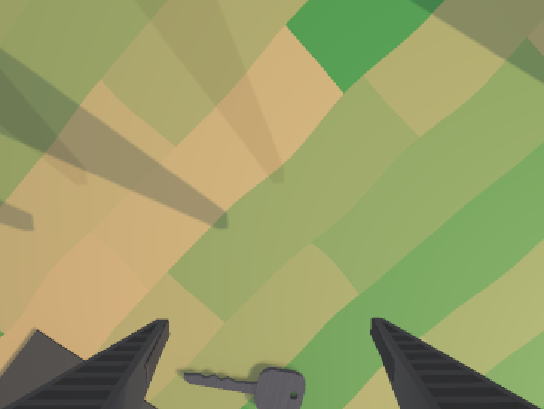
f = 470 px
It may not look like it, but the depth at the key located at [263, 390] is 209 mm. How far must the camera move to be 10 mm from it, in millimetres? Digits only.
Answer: 199
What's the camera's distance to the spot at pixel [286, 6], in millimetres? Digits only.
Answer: 181
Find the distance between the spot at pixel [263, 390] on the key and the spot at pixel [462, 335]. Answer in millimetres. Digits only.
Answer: 94
